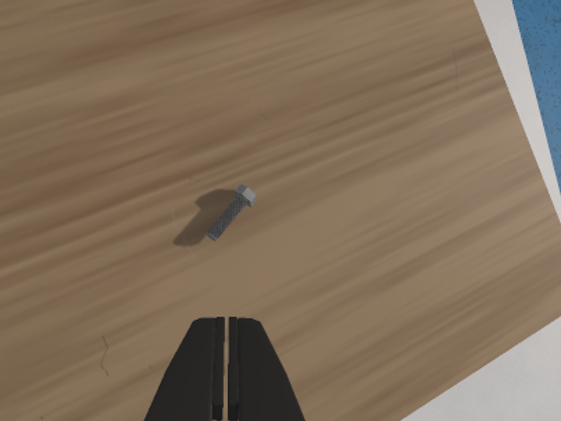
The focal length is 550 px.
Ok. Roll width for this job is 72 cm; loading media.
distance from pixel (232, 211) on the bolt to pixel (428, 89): 9.1 cm
